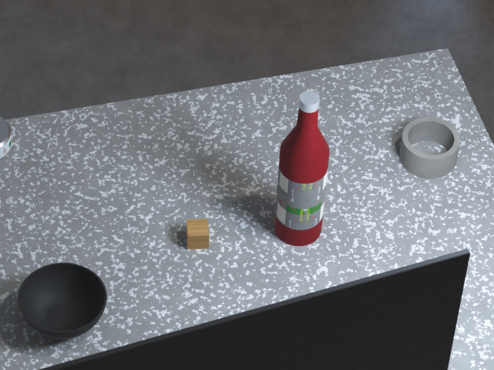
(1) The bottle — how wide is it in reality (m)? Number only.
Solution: 0.07
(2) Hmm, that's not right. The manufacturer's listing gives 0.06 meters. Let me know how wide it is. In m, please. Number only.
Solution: 0.06
